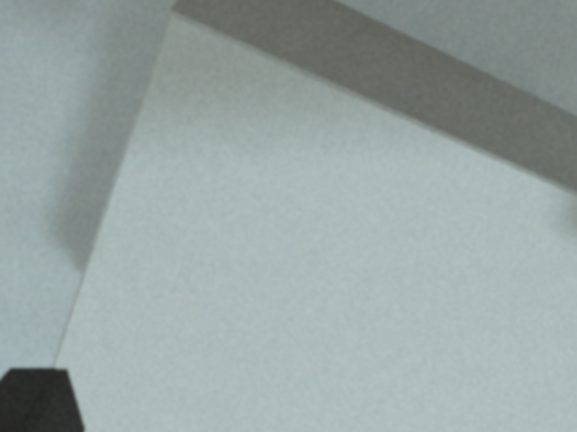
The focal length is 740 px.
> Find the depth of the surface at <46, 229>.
About 10 in.
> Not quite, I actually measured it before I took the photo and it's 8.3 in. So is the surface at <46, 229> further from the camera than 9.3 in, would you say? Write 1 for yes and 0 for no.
0
